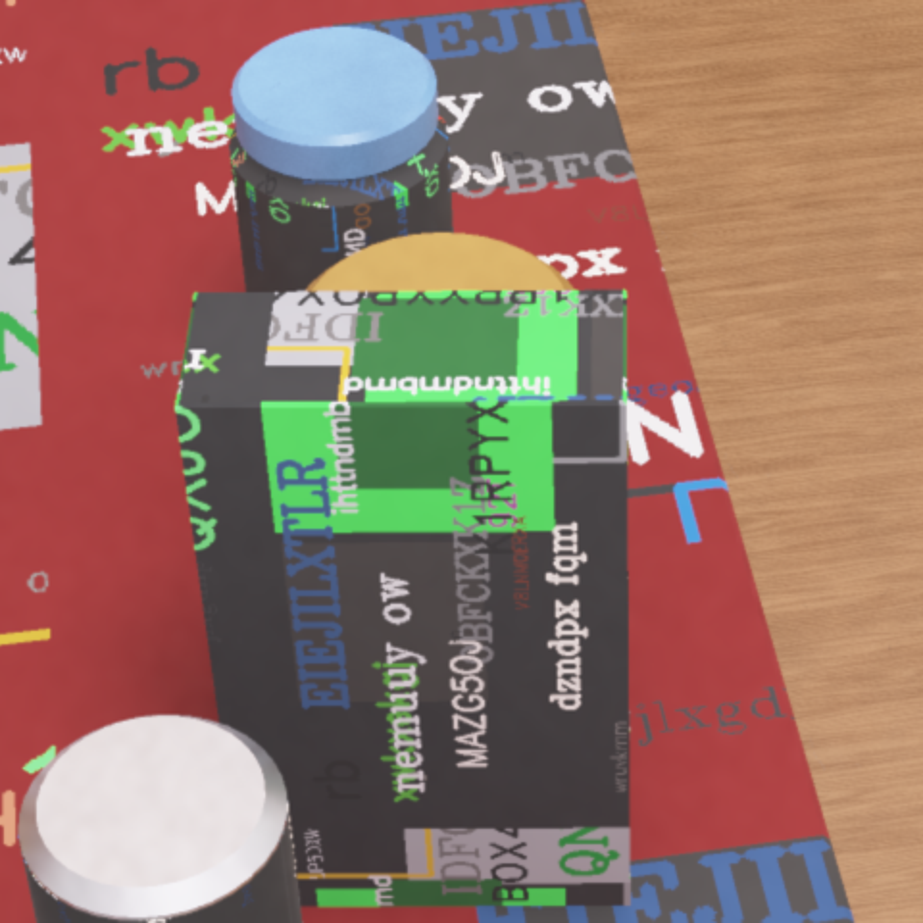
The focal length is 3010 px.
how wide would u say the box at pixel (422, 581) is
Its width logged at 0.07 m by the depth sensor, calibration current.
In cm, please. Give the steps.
Actual span ≈ 7.0 cm (given)
There's nothing to calculate: the width is 7.0 cm.
